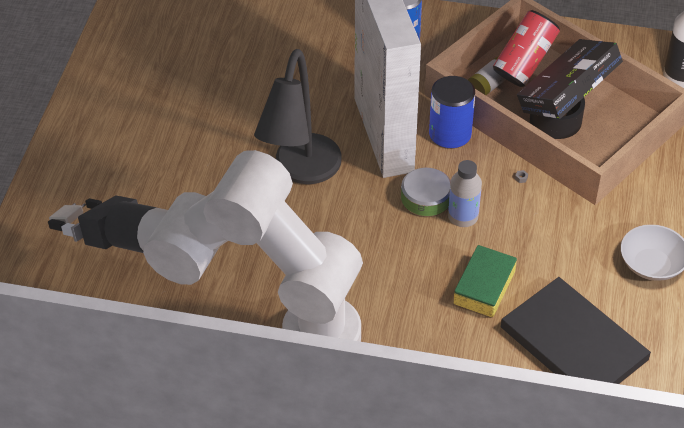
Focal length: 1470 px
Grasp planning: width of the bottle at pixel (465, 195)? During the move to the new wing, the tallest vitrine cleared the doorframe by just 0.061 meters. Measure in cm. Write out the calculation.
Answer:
Depth ≈ 237.9 cm
Edge pixels: (450, 192), (480, 195)
Size in the image = sqrt((480 - 450)^2 + (195 - 192)^2) = 30 px
Real size = depth * size in the image / focal length = 237.9 * 30 / 1470 = 4.9 cm
